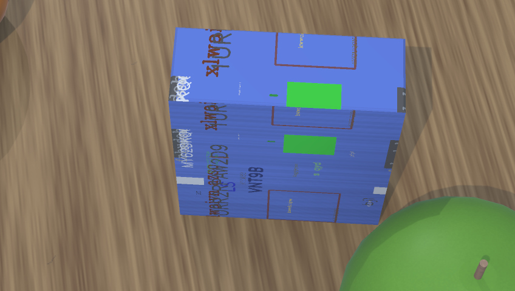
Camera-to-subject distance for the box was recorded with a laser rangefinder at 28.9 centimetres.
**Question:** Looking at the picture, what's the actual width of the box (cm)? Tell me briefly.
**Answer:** 5.5 centimetres

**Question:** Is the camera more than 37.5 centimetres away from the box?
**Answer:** no

